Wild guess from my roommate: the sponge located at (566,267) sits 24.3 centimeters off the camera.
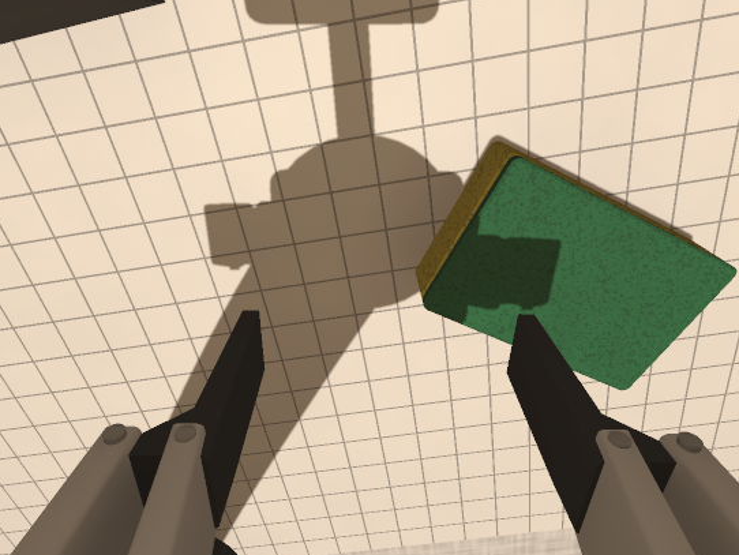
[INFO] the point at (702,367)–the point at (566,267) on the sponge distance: 13.2 centimeters
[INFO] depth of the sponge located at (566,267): 19.1 centimeters
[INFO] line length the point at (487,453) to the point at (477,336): 8.7 centimeters
